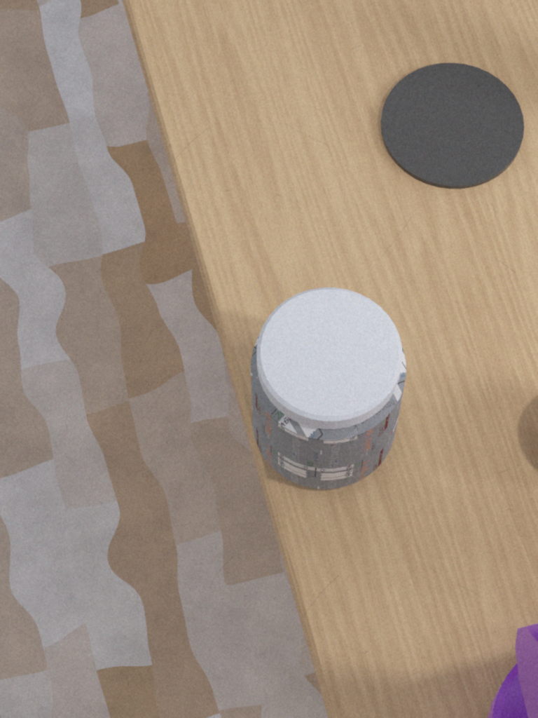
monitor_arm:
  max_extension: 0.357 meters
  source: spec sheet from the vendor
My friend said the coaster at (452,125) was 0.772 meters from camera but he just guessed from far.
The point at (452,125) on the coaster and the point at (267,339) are 0.239 meters apart.
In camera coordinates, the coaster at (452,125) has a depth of 0.997 meters.
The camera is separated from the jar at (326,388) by 0.822 meters.
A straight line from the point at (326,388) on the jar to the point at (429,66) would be 0.283 meters long.
